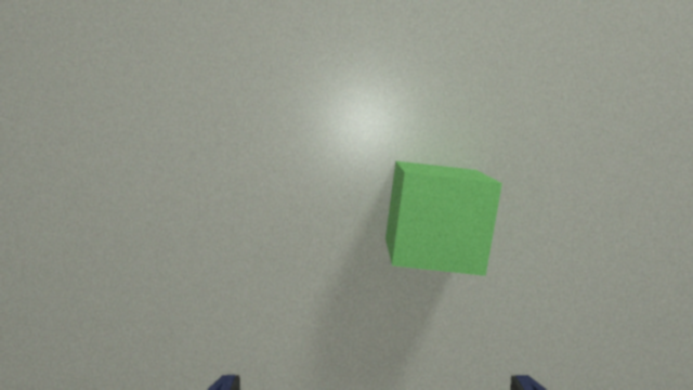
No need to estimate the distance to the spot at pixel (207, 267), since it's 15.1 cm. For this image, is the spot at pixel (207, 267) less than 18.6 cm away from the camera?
Yep
